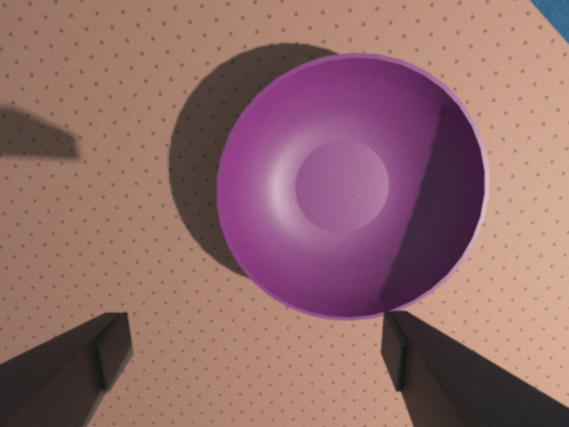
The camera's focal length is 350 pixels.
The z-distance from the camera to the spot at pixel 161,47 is 28.3 centimetres.
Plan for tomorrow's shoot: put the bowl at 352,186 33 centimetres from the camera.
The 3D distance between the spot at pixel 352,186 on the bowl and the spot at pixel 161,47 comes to 19.4 centimetres.
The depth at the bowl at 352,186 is 30.1 centimetres.
